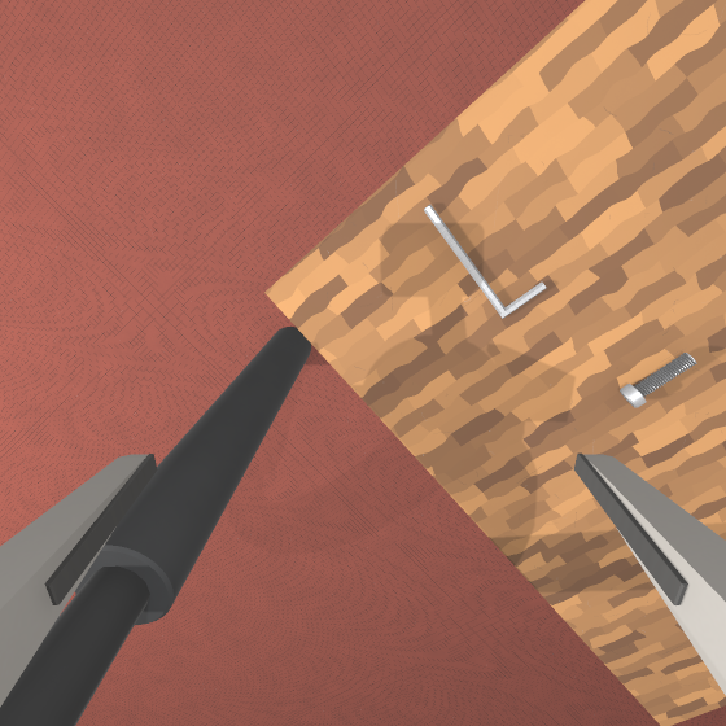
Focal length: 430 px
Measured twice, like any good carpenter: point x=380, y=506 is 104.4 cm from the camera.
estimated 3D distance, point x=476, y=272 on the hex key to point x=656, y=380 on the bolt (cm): 12.8
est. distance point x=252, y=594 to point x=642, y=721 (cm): 117.7
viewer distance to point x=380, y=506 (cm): 104.4
